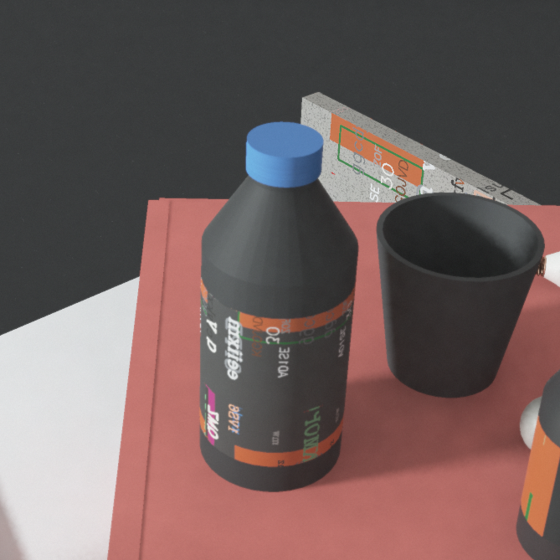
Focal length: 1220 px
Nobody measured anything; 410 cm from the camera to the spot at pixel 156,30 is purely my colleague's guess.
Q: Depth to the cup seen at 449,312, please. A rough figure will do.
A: 55 cm
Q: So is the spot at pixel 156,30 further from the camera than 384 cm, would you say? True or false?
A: false
